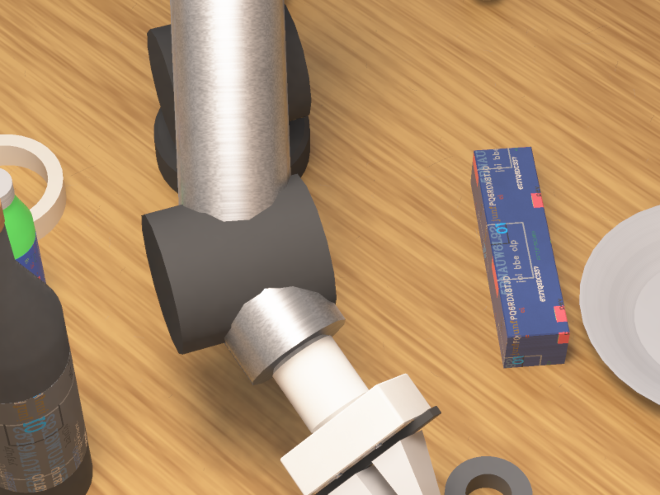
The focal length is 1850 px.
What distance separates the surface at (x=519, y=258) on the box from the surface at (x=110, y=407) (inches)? 12.6
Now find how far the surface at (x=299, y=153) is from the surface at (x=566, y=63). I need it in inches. 10.1
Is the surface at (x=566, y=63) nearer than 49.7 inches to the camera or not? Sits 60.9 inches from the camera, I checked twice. no
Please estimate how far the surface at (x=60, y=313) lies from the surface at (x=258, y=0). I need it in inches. 9.1
